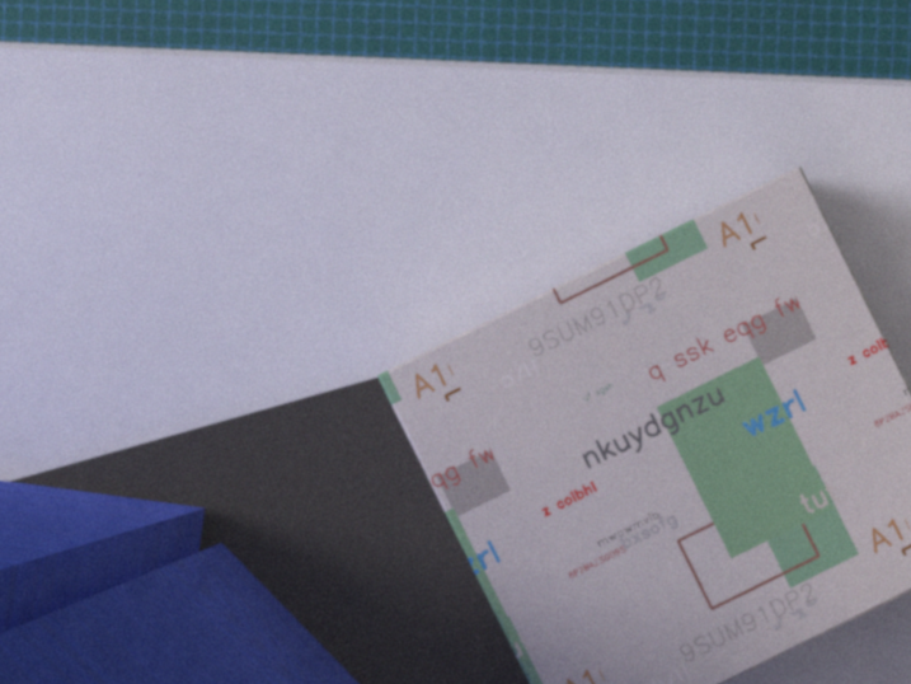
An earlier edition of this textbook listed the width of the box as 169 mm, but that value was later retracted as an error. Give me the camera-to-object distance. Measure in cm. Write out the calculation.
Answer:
Actual span ≈ 12.4 cm
Opposite edges: (472, 568), (895, 358)
Span in pixels = √((895 - 472)² + (568 - 358)²) = 472 px
Focal length ≈ 2320 px
Depth = focal length × actual span / span in pixels = 2320 × 12.4 / 472 = 60.9 cm
